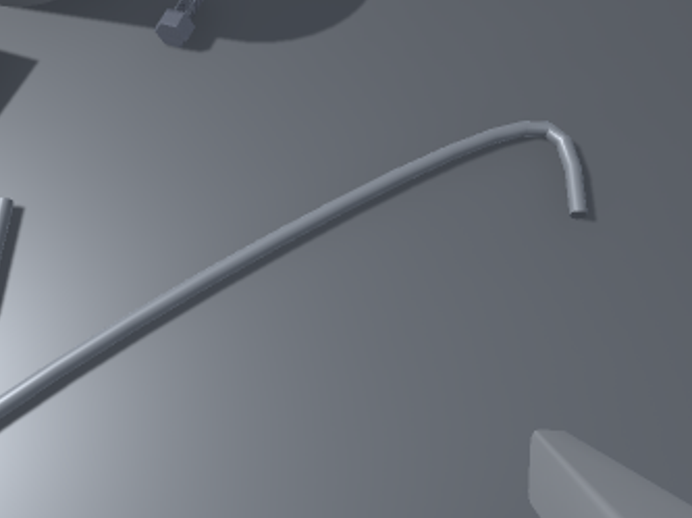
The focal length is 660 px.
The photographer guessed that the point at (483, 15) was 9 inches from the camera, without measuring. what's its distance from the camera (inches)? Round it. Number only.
10
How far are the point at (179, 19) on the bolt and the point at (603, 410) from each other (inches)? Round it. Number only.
7
